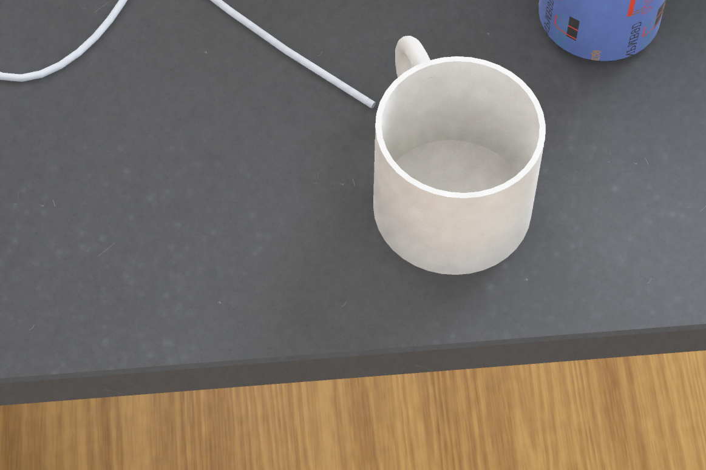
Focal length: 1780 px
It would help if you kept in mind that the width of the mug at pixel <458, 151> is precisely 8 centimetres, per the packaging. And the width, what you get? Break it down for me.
Actual span = 8.0 cm (your figure)
So the width is 8.0 cm.
